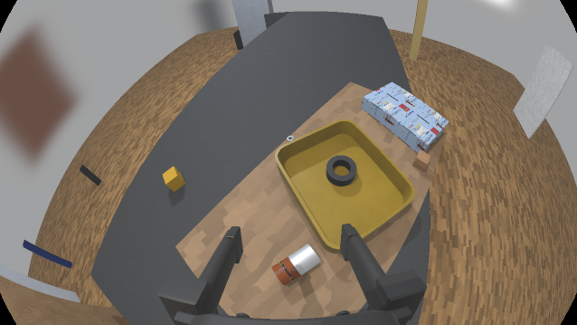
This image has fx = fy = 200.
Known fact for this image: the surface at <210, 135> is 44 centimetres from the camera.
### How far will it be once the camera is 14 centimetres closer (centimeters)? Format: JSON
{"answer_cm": 30}

